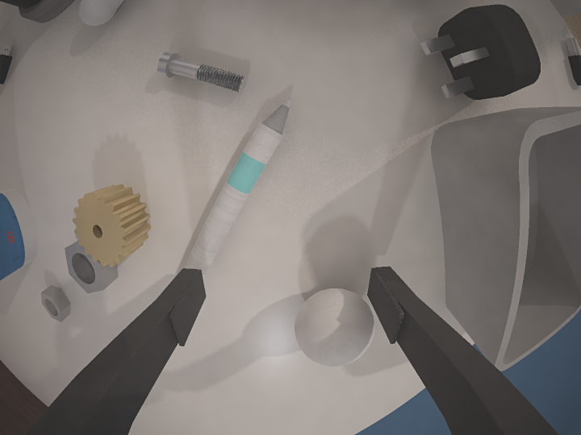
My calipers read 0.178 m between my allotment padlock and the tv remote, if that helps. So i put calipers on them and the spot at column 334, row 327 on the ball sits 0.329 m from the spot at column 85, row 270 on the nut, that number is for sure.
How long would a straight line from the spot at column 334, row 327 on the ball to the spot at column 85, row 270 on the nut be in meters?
0.329 m
